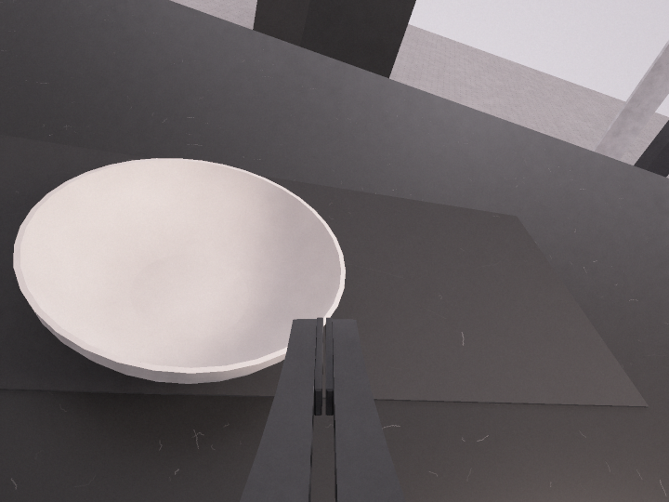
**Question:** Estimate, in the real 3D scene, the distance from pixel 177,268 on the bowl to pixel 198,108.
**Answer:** 26.8 cm.

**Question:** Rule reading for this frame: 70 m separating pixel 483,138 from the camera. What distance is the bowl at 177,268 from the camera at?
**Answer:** 33.3 cm.

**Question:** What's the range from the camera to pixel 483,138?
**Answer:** It looks closer to 70.2 cm, so I'd double-check that 70 m.

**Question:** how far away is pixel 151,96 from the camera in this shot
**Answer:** 52.4 cm.

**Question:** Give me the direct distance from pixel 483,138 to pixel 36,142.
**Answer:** 56.8 cm.

